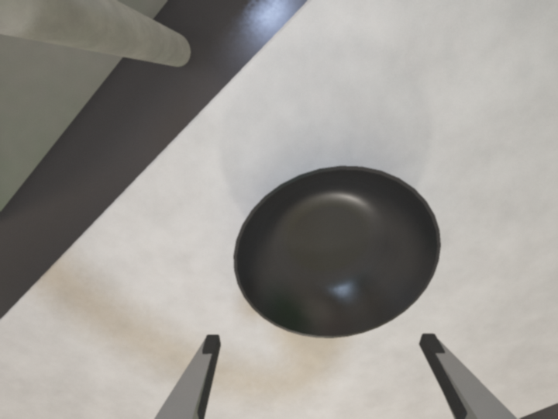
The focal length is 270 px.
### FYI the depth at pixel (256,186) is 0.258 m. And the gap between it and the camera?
0.258 m.

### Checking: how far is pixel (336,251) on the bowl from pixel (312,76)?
0.169 m.

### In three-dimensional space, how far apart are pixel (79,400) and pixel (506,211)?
0.6 m.

